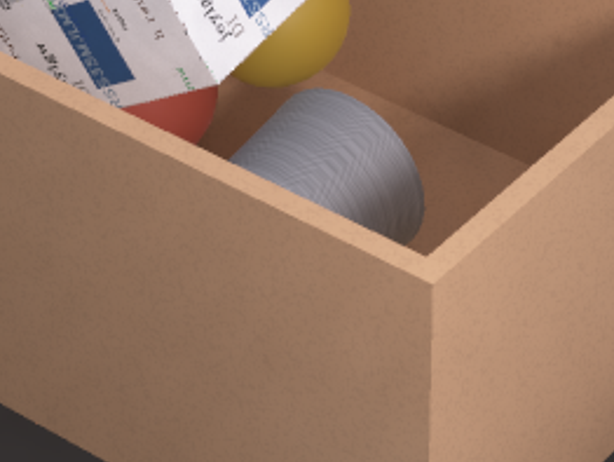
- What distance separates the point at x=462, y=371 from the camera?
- Around 1.095 m.
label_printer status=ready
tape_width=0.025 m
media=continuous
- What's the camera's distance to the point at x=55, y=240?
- Around 1.176 m.
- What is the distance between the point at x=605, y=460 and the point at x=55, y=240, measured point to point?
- Around 0.233 m.
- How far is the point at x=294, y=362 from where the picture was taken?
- Around 1.121 m.
